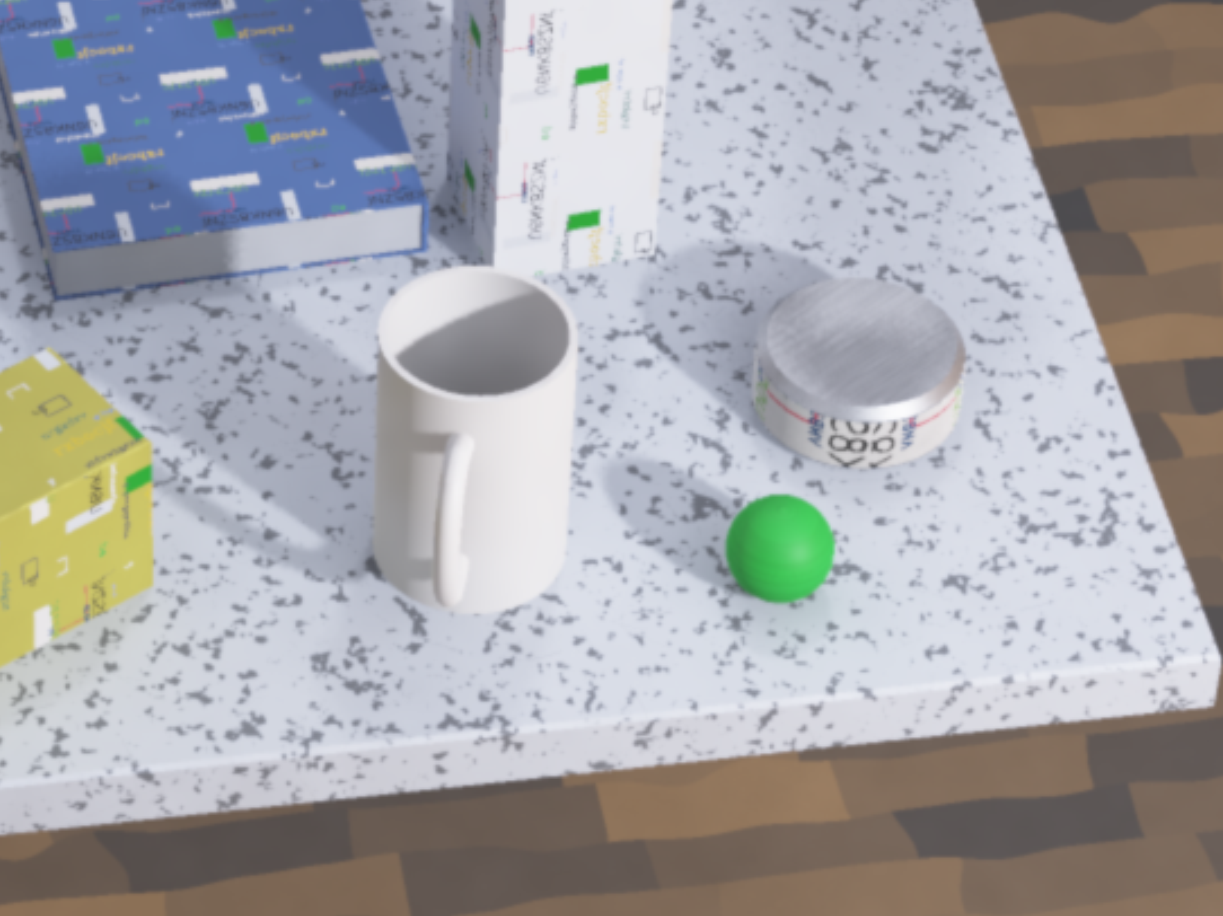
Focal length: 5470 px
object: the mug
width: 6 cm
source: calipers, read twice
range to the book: 187 cm
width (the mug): 6 cm
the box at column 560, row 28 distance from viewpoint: 177 cm
